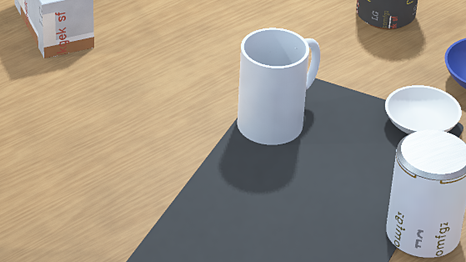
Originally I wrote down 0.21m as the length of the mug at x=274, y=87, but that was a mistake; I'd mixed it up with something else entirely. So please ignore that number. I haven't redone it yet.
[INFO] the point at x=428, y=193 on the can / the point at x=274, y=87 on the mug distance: 0.22m
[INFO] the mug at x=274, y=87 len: 0.12m
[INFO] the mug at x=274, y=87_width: 0.07m
